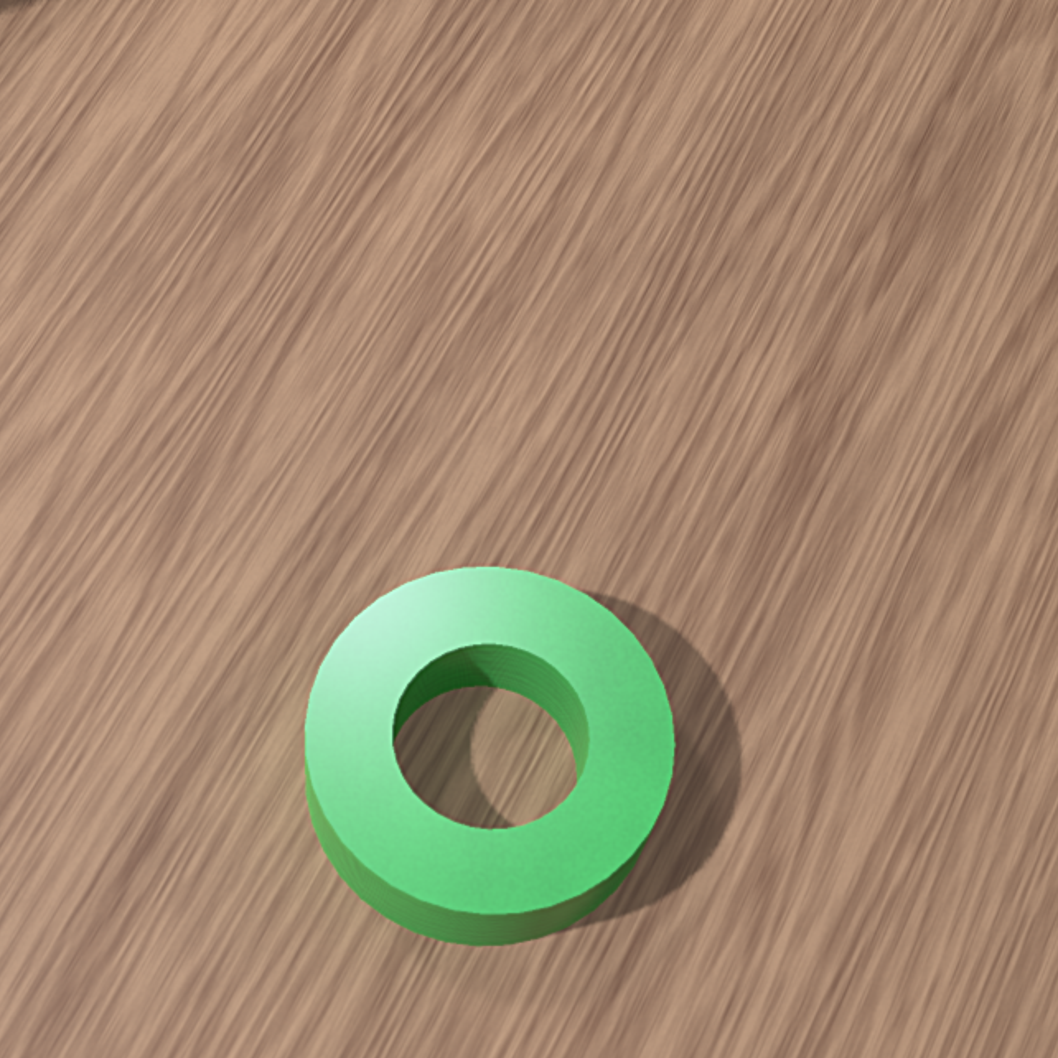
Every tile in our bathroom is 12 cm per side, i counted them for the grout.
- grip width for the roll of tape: 5.9 cm
